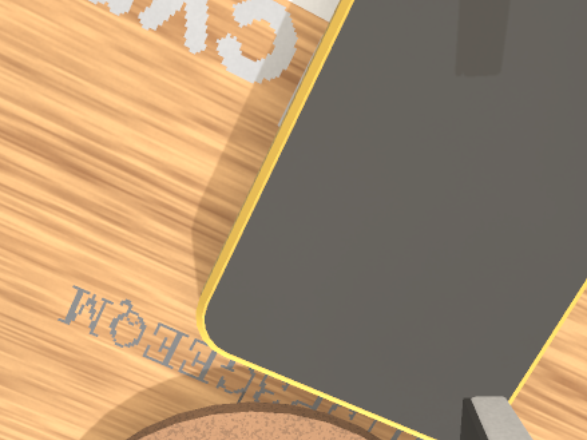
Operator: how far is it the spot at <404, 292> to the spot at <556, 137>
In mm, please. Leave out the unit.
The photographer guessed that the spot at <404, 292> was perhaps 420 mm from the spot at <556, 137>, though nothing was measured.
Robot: 43
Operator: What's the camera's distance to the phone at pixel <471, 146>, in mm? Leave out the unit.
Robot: 135
